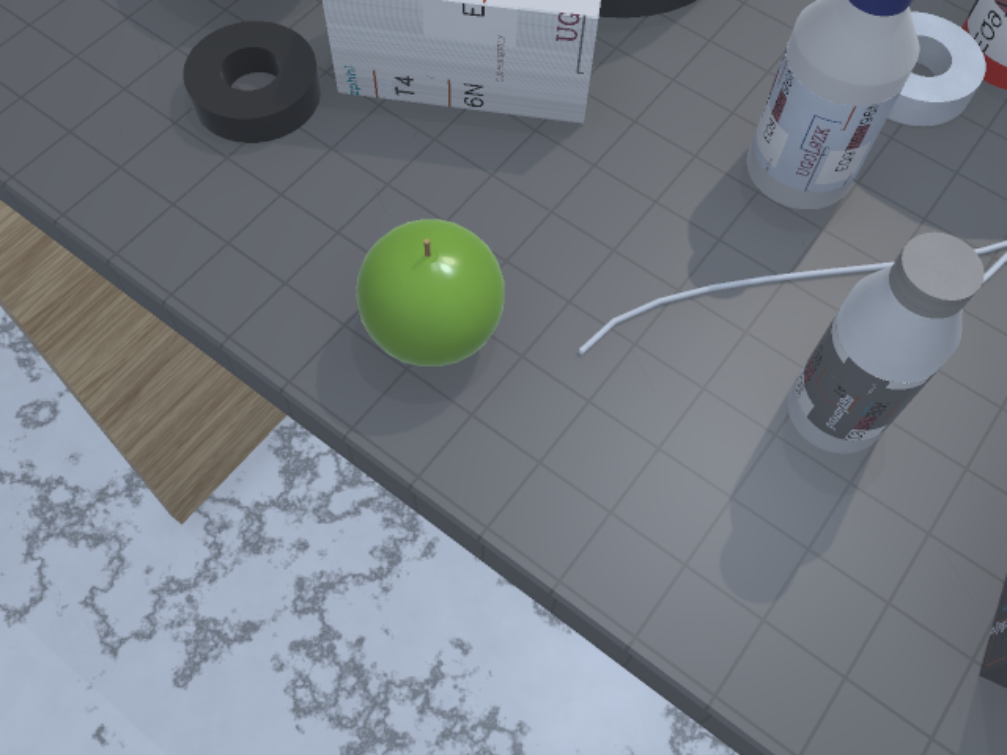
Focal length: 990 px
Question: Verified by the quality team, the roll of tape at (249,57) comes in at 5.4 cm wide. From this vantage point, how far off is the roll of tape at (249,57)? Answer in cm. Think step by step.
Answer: Physical size = 5.4 cm, as given
Opposite edges: (190, 94), (316, 69)
Size in pixels = √((316 - 190)² + (94 - 69)²) = 128 px
Depth = focal length · physical size / size in pixels = 990 · 5.4 / 128 = 41.8 cm
